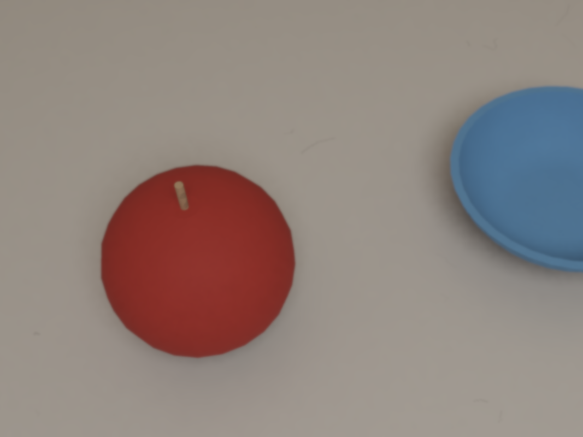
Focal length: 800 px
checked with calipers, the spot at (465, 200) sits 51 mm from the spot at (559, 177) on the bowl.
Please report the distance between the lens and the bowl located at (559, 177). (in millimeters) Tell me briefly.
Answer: It's 302 mm away.
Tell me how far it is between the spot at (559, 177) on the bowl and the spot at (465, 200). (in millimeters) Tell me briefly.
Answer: 51 mm, going by the figure you gave.
